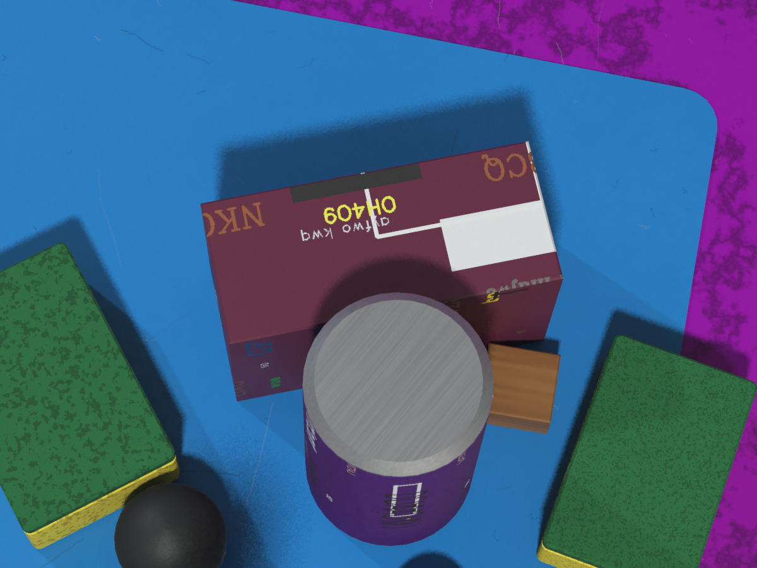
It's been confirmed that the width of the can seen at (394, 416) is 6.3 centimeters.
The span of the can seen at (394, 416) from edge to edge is 6.3 centimeters.
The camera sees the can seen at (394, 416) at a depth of 73.8 centimeters.
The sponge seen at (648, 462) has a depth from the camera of 82.9 centimeters.
